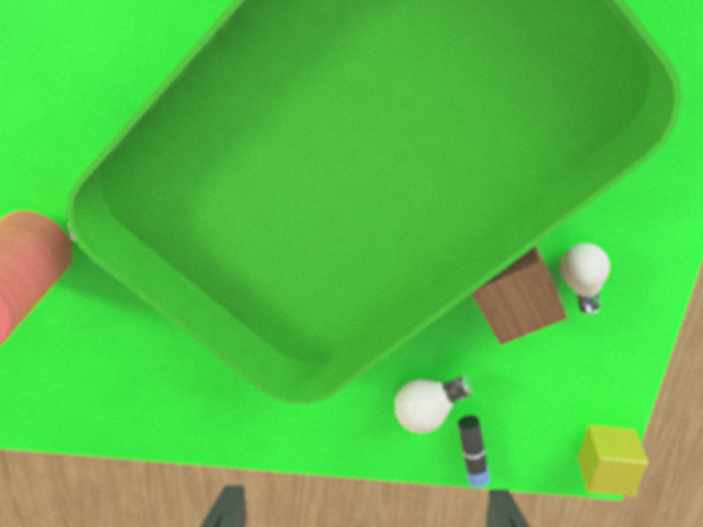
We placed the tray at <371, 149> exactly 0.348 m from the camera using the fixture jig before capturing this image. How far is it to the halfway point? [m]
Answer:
0.174 m
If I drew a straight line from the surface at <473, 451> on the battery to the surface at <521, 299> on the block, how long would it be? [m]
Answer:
About 0.126 m
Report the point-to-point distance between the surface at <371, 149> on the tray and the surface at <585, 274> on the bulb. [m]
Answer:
About 0.125 m
